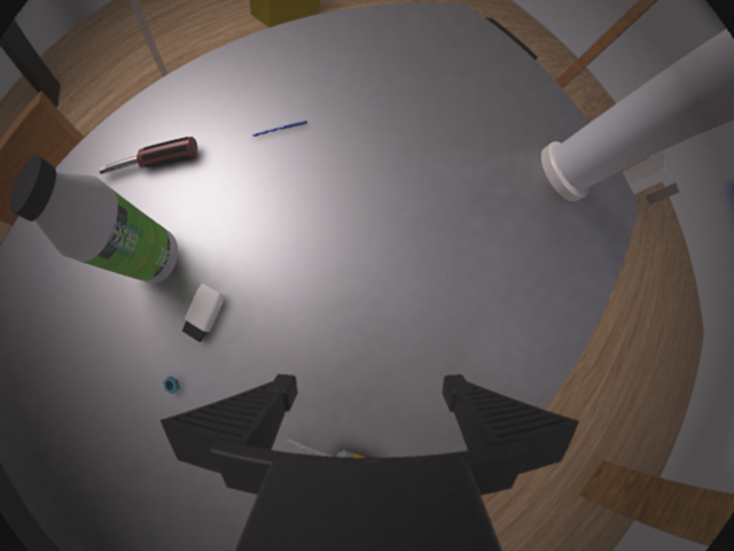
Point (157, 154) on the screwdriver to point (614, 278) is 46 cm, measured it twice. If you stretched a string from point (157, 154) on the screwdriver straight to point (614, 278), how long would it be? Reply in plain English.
It comes to 46 cm.

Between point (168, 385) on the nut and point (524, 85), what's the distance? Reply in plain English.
48.1 cm

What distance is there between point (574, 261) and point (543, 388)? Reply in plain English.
12.6 cm

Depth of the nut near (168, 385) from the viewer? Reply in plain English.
13.1 cm.

